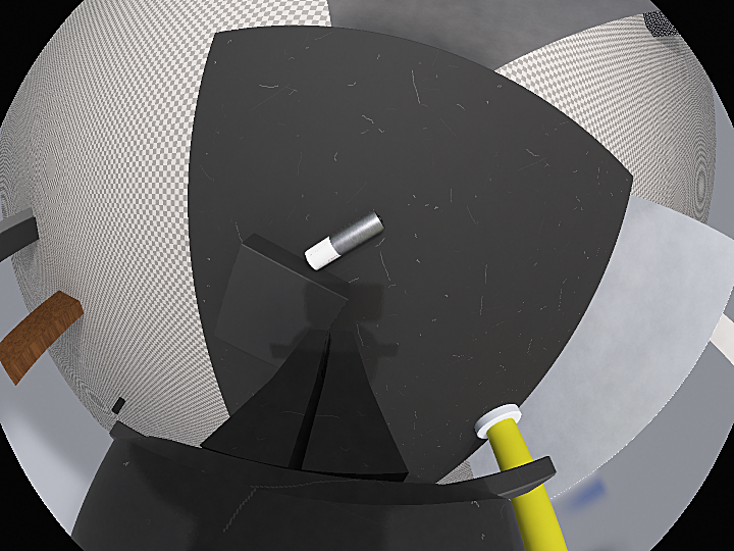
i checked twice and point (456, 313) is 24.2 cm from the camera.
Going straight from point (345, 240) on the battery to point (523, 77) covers 102.8 cm.
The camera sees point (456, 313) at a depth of 24.2 cm.
